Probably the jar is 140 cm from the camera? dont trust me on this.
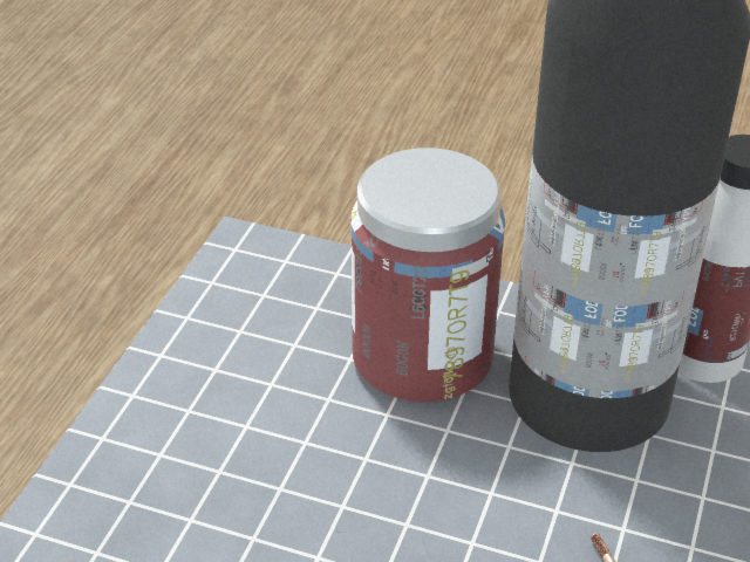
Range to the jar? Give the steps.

Physical size ≈ 7.6 cm
Edge pixels: (352, 274), (499, 274)
Size in pixels = 499 - 352 = 147 px
Focal length ≈ 1320 px
Depth = focal length * physical size / size in pixels = 1320 * 7.6 / 147 = 68.2 cm
